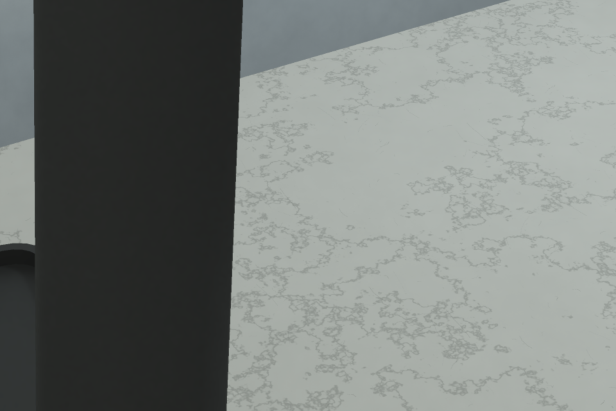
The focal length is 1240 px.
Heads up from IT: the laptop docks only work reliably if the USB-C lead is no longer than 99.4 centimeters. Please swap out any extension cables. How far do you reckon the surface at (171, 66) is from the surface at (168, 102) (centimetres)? 1 centimeter
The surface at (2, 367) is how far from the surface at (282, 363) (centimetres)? 16.7 centimeters
